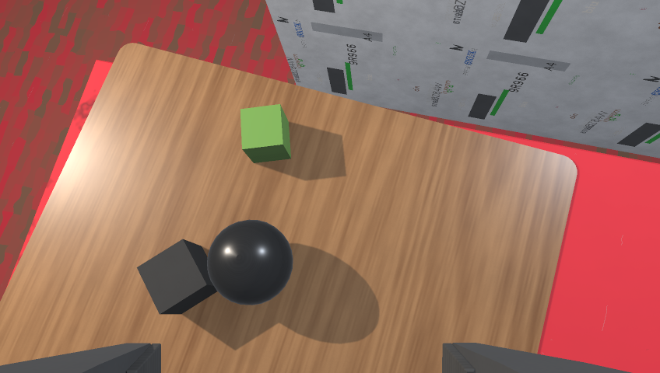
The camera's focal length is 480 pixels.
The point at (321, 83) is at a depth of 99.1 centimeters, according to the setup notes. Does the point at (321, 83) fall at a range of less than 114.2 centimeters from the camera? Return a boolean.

true

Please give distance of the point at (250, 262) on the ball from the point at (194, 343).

It comes to 8.8 centimeters.

